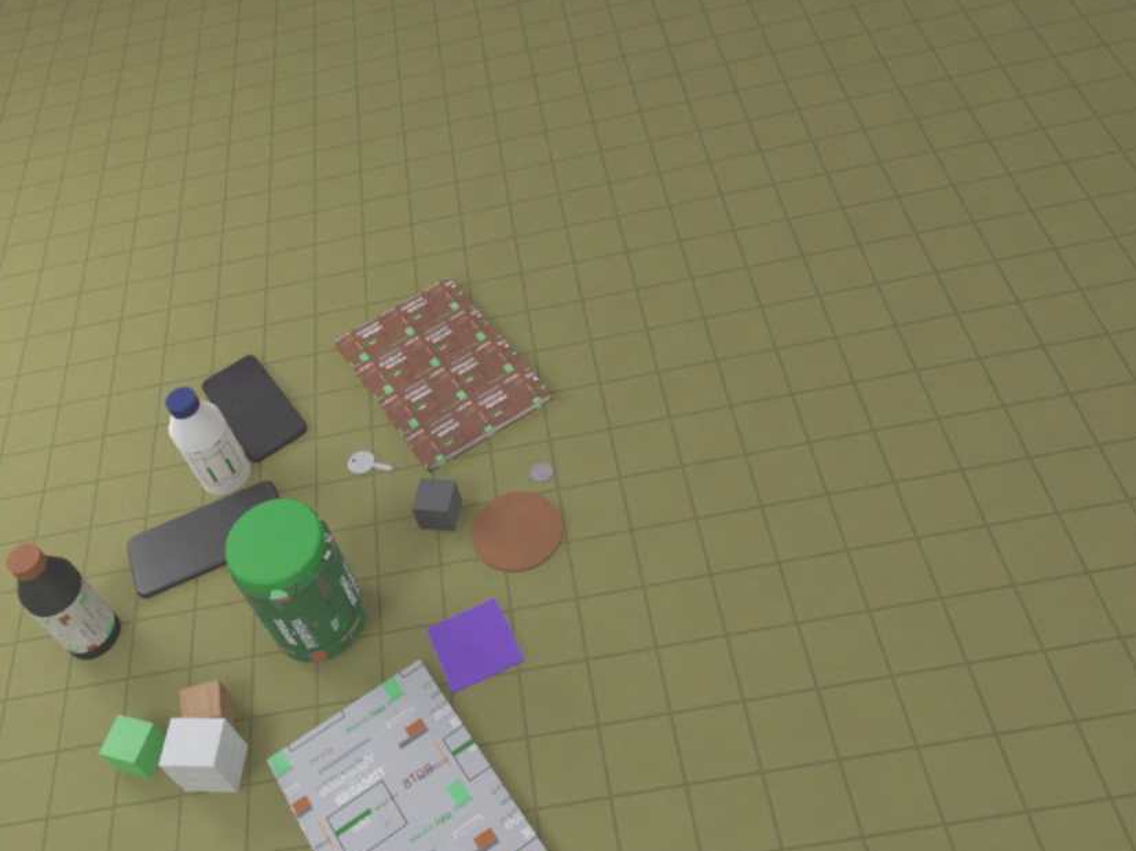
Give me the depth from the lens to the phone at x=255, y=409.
1239 mm
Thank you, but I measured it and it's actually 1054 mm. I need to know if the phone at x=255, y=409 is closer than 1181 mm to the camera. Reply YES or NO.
YES
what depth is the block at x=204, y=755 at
801 mm
